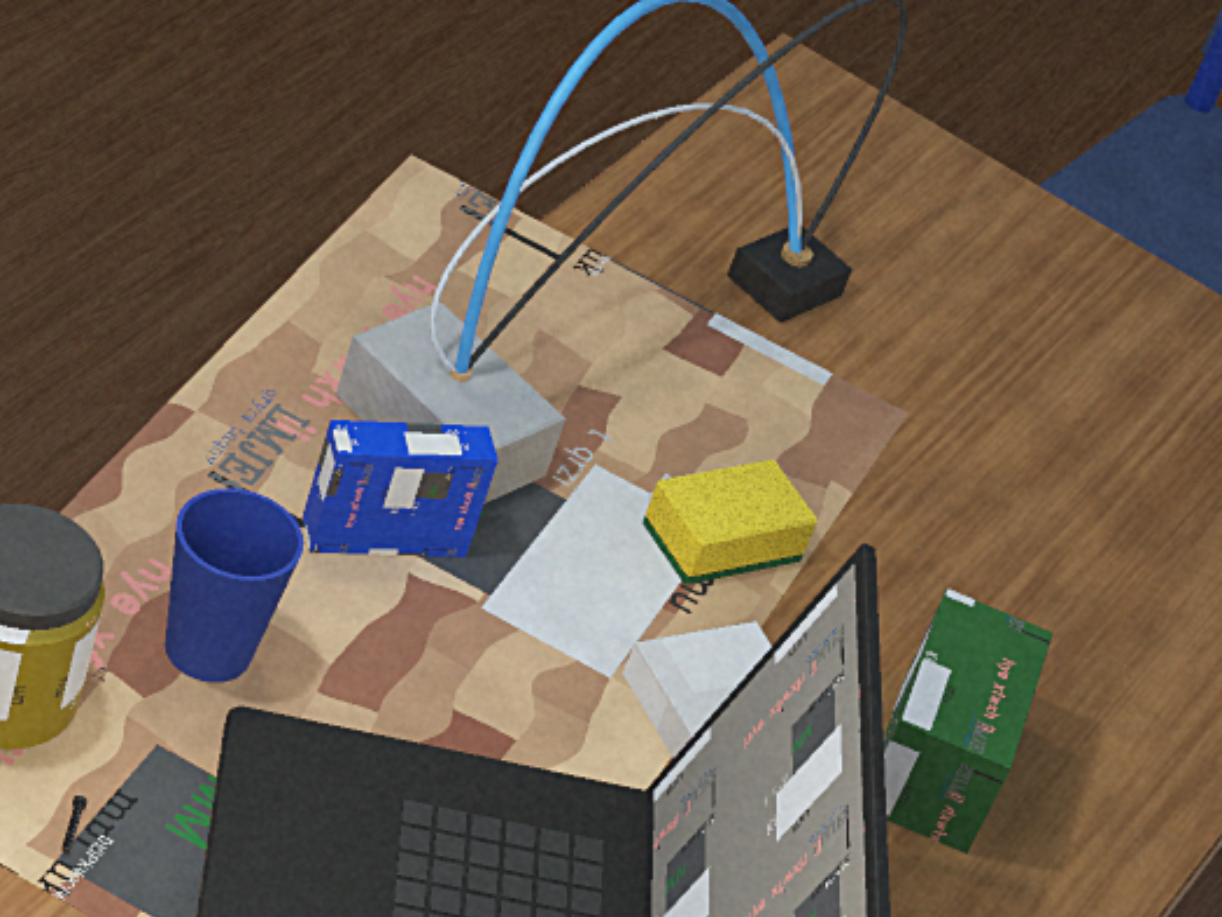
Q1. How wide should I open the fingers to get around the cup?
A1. 0.2 ft

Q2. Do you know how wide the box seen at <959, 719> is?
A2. 0.2 ft

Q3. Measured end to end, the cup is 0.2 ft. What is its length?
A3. 0.2 ft

